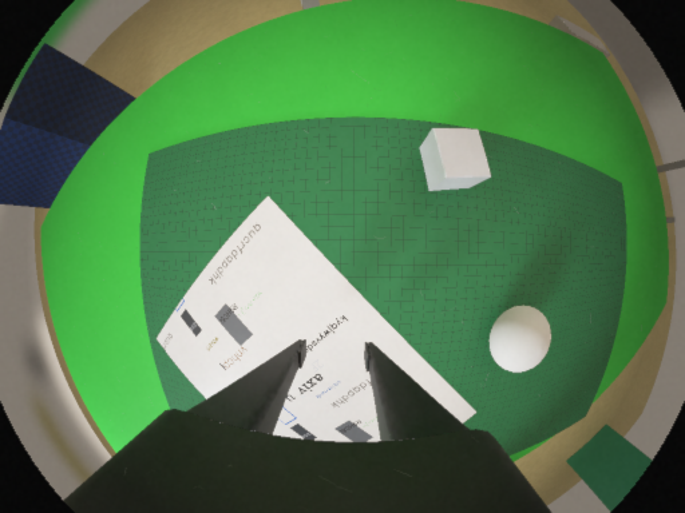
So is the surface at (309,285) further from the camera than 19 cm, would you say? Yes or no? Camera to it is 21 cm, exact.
Yes.

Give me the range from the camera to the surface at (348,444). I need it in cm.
5

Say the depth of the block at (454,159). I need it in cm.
15.5

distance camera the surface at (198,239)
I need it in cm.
21.5

